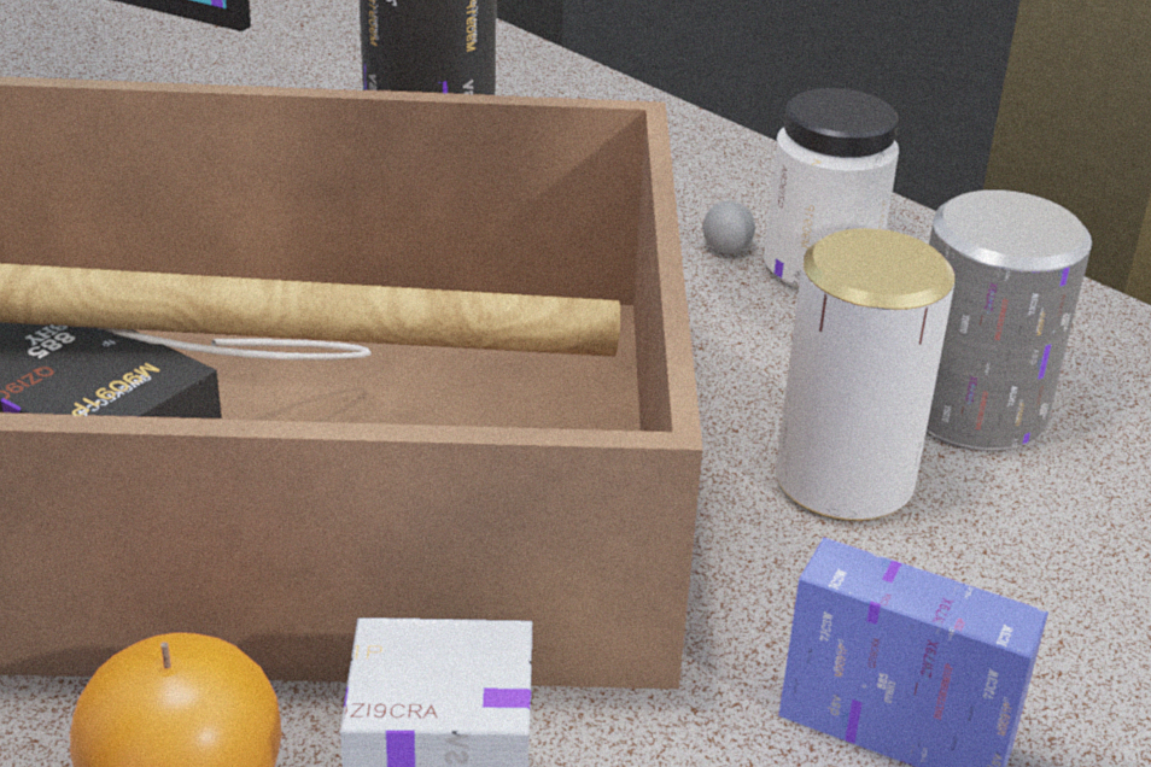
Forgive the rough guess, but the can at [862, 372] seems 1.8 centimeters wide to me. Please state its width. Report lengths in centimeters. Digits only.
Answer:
6.4
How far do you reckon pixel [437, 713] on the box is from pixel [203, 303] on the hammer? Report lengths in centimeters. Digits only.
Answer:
22.9
